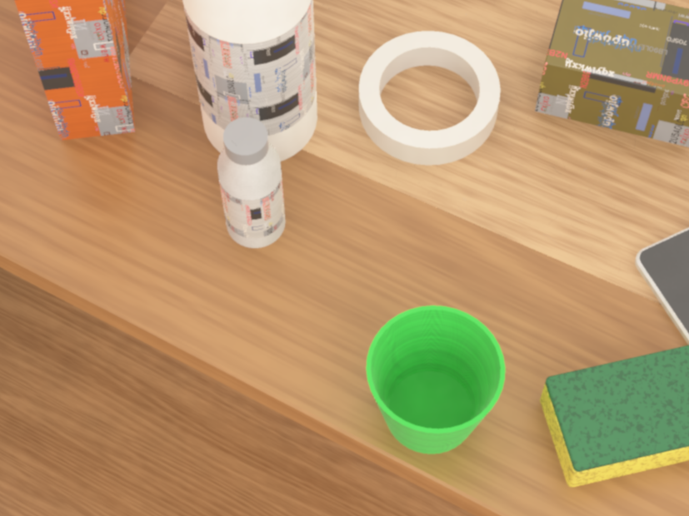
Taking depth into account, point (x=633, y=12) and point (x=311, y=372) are 14.1 inches apart.
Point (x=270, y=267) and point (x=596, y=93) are 10.7 inches apart.
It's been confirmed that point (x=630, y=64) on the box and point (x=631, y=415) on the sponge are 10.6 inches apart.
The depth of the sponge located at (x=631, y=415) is 38.8 inches.
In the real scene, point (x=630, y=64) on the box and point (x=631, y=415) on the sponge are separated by 10.6 inches, point to point.
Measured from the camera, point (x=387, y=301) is 42.1 inches away.
